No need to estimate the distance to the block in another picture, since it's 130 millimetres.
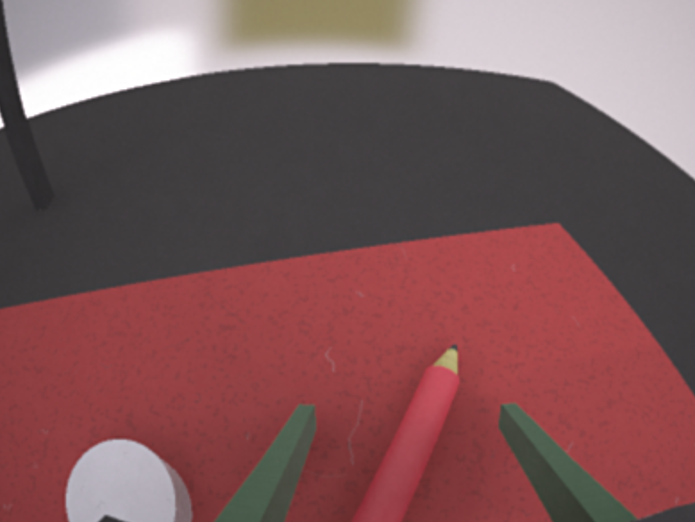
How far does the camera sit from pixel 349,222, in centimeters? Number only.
174.6
